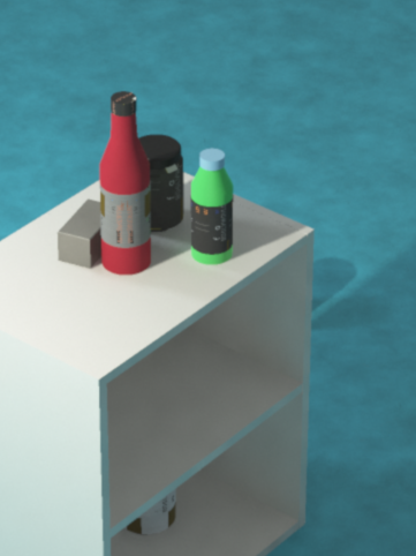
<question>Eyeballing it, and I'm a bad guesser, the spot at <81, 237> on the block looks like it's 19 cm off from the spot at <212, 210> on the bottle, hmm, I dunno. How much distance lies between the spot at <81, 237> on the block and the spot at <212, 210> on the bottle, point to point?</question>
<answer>About 16 cm</answer>
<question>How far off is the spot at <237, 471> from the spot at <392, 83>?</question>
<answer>About 117 cm</answer>
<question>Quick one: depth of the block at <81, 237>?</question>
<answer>About 303 cm</answer>
